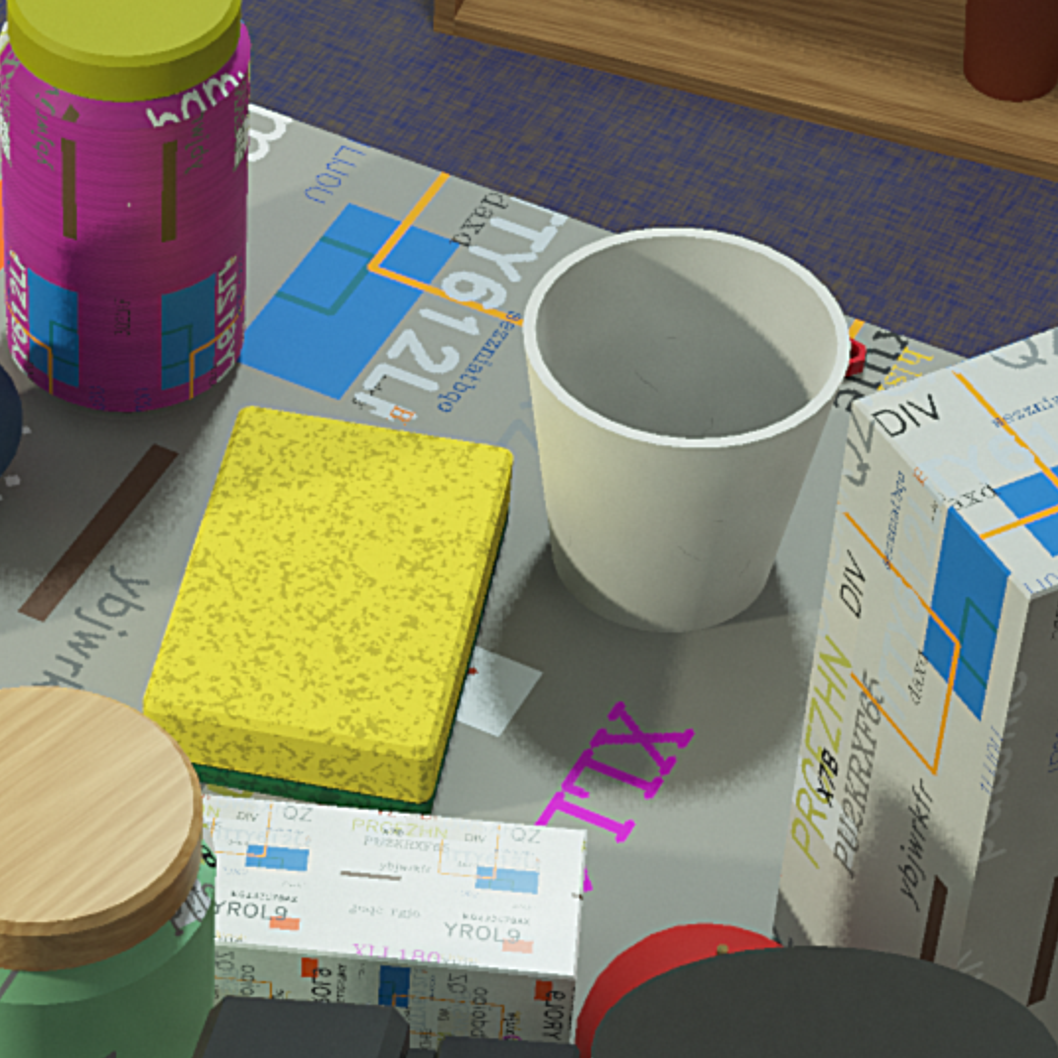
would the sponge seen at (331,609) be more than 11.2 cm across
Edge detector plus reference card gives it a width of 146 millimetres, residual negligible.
Yep
